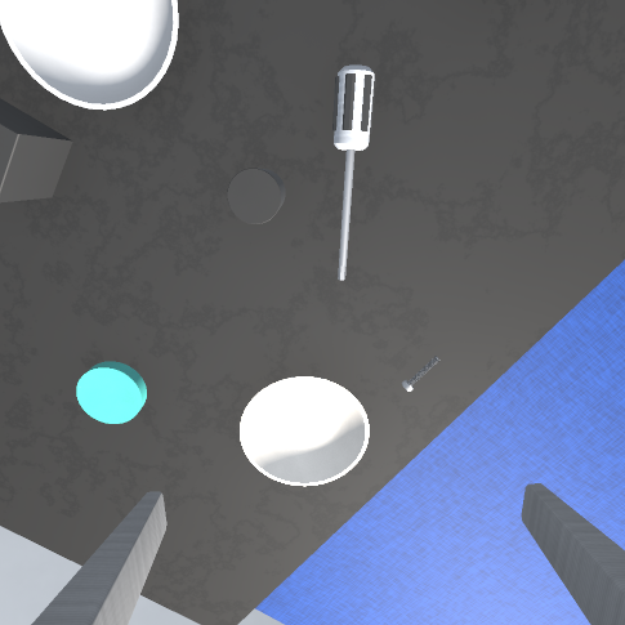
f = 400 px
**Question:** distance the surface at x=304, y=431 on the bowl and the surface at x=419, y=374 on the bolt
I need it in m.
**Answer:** approximately 0.104 m

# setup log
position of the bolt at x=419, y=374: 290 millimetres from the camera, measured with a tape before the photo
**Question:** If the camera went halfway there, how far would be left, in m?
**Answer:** 0.145 m

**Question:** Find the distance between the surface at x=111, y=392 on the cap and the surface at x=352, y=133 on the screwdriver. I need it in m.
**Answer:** approximately 0.235 m

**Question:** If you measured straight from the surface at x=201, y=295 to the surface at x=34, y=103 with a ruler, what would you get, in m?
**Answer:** approximately 0.145 m

